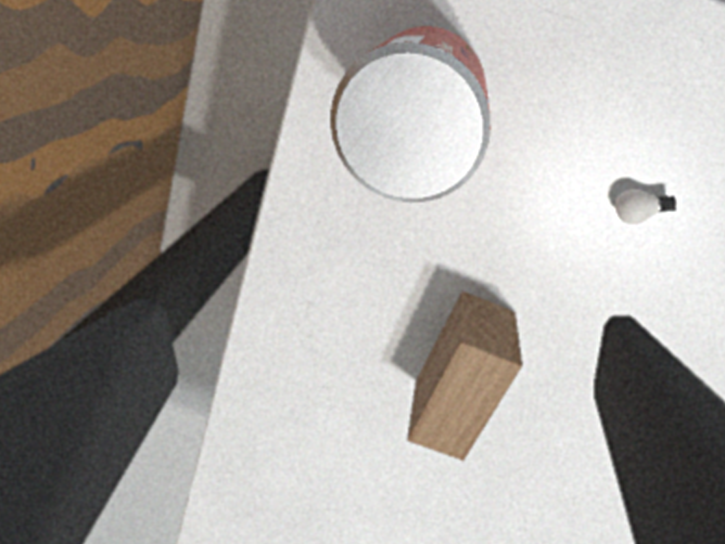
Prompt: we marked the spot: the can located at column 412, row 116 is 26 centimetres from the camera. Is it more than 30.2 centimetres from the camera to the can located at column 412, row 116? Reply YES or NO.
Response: NO

